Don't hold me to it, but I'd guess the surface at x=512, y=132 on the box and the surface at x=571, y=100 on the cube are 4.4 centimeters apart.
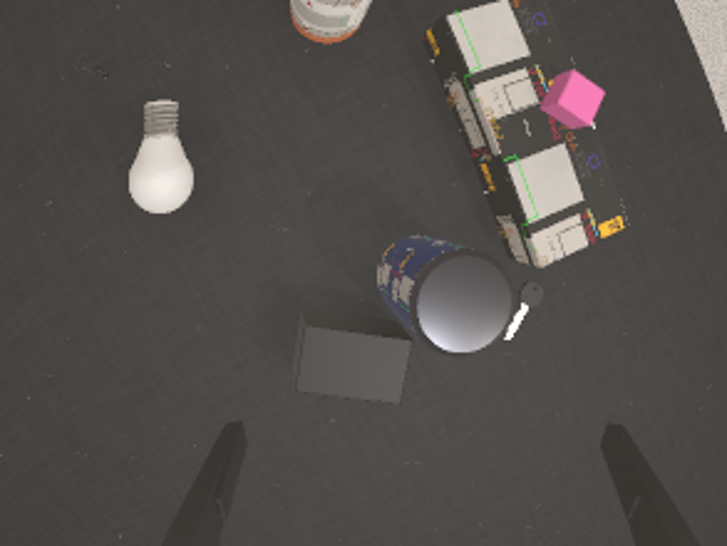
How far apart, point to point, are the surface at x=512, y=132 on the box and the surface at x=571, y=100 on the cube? Straight-line distance, the surface at x=512, y=132 on the box to the surface at x=571, y=100 on the cube: 4.8 centimeters.
